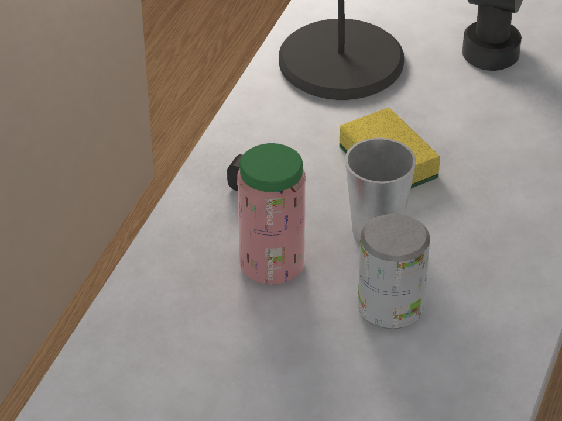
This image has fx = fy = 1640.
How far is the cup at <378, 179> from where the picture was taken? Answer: 190 cm
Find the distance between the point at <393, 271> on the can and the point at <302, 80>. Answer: 44 cm
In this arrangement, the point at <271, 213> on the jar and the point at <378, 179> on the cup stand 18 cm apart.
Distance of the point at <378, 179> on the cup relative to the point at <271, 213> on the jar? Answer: 18 cm
